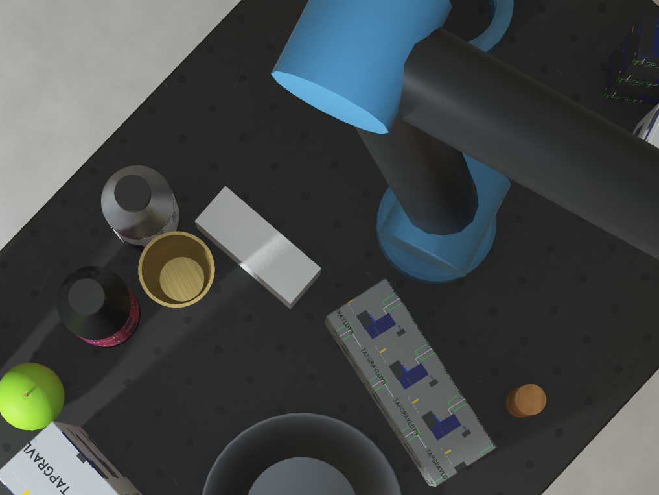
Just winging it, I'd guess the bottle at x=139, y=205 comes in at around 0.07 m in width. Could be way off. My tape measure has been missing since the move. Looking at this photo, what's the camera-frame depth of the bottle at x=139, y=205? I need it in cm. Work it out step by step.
True size: about 5.9 cm
Edge pixels: (109, 223), (169, 187)
Size in pixels = sqrt((169 - 109)^2 + (223 - 187)^2) = 70 px
Focal length: about 2030 px
Distance from the camera = focal length * true size / size in pixels = 2030 * 5.9 / 70 = 171.1 cm
